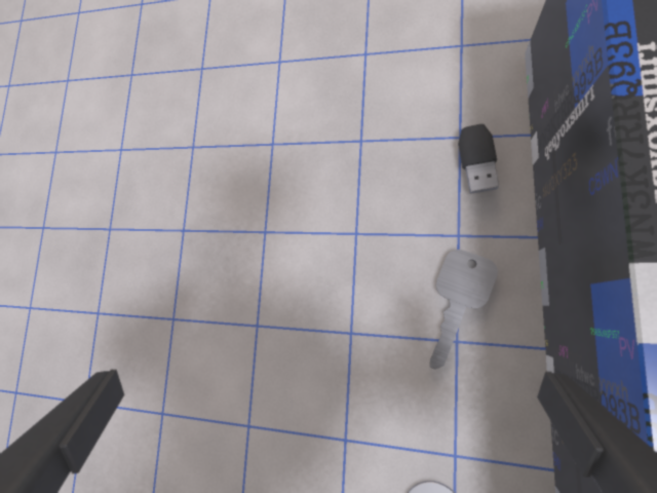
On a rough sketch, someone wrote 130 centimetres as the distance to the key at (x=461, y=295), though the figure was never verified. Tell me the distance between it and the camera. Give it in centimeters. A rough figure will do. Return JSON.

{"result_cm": 17}

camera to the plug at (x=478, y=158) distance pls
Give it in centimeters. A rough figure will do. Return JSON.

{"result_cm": 18}

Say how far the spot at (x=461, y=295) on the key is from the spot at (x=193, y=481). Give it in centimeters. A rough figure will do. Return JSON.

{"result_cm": 16}

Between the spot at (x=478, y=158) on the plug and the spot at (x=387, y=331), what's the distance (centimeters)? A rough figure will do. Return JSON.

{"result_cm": 9}

